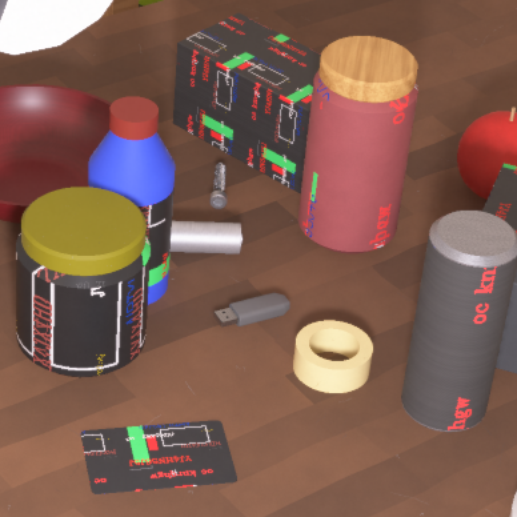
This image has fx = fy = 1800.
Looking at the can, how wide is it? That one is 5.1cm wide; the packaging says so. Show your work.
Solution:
Real size ≈ 5.1 cm (given)
So the width is 5.1 cm.
